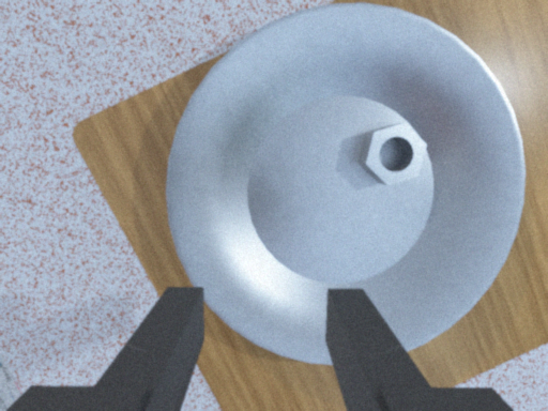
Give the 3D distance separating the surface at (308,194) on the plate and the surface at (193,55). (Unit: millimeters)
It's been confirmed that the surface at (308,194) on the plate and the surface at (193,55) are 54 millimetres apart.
54 millimetres
